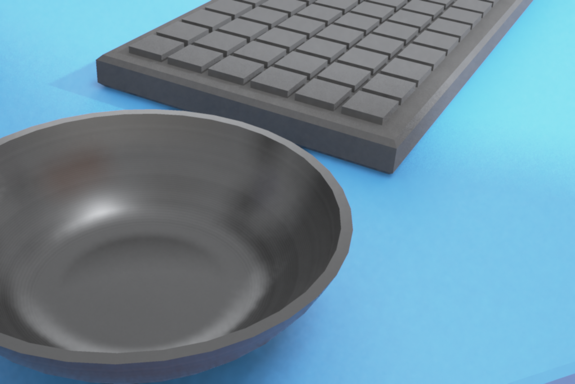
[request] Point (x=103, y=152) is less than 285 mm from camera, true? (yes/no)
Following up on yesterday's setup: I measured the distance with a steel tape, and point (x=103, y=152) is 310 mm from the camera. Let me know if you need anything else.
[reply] no
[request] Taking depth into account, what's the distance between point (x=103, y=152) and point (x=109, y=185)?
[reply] approx. 14 mm
